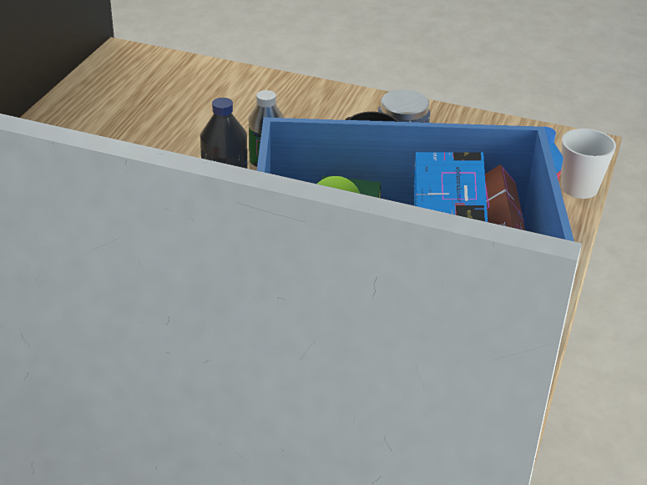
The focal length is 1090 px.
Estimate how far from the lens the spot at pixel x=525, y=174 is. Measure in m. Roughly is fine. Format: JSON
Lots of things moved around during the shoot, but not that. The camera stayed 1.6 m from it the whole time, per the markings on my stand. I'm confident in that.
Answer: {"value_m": 1.6}
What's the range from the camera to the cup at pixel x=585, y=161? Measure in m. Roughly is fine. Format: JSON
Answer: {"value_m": 1.7}
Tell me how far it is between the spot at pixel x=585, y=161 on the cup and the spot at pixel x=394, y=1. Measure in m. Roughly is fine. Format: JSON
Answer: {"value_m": 2.3}
